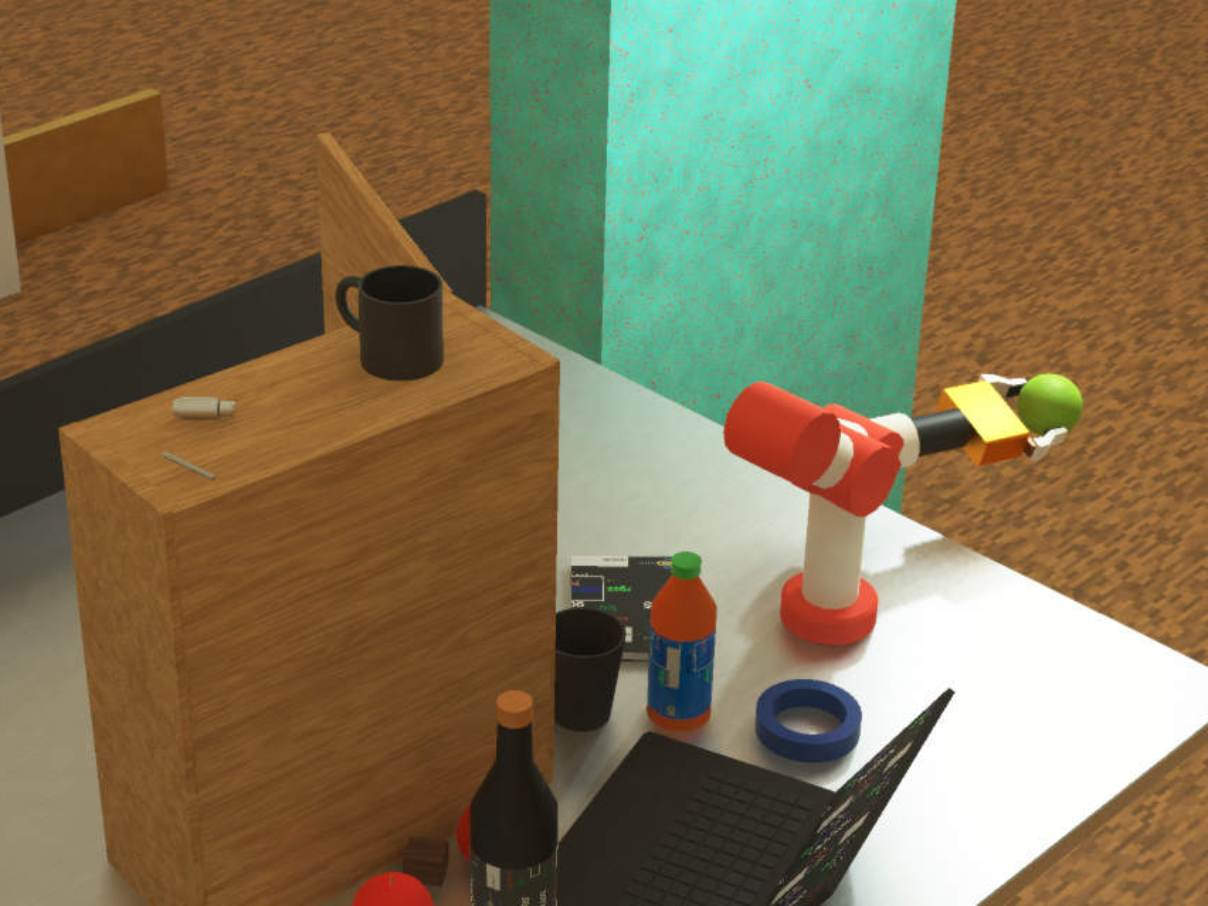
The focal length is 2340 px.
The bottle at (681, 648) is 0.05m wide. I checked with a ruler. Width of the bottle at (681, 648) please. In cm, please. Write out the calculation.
Real size ≈ 5.0 cm (as stated)
No estimate is needed, so the answer is 5.0 cm.
